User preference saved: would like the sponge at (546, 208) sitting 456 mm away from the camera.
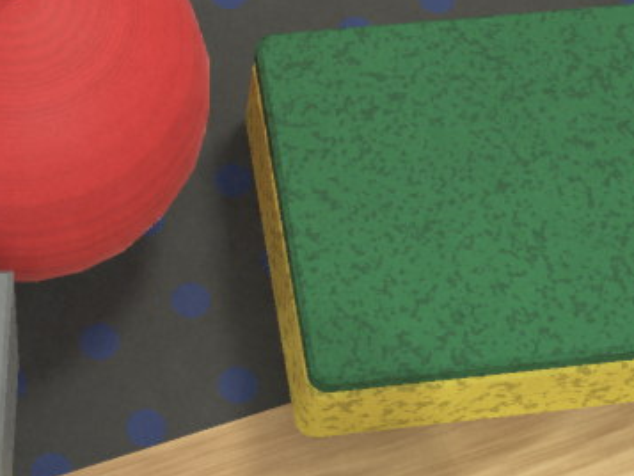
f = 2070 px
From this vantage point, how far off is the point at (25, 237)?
Roughly 352 mm.
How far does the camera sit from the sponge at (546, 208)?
It's 376 mm away.
